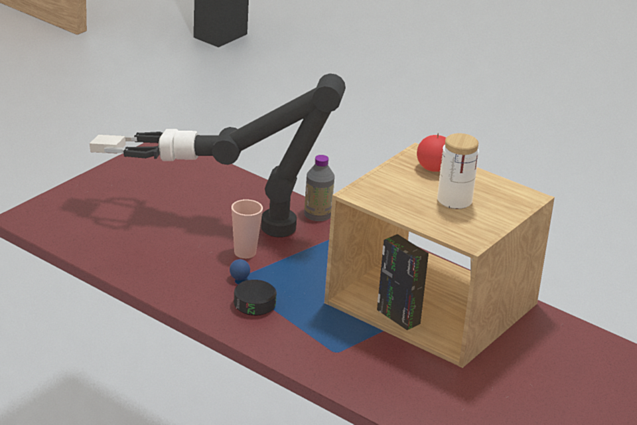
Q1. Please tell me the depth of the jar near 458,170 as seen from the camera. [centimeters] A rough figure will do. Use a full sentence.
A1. The depth of the jar near 458,170 is 285 centimetres.

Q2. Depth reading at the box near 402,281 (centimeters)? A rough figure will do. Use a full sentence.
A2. The distance from the camera to the box near 402,281 is 293 centimetres.

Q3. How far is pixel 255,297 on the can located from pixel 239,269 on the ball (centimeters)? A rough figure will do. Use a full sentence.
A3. The vector from pixel 255,297 on the can to pixel 239,269 on the ball has a length of 11 centimetres.

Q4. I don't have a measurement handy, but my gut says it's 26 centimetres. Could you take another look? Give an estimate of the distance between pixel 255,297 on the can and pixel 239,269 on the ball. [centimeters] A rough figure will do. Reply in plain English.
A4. Straight-line distance, pixel 255,297 on the can to pixel 239,269 on the ball: 11 centimetres.

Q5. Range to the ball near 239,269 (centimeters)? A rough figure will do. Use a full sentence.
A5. Measured from the camera, the ball near 239,269 is 307 centimetres away.

